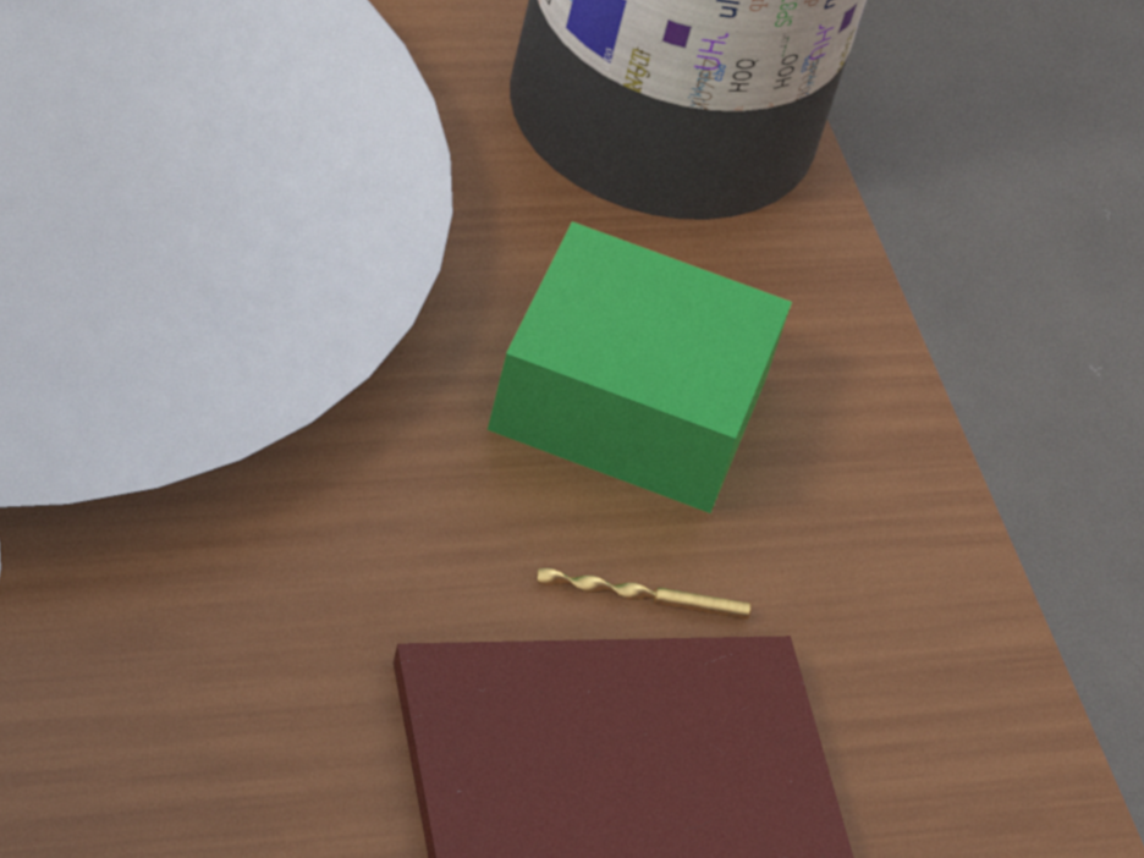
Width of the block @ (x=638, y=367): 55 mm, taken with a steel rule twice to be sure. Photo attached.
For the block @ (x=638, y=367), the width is 55 mm.
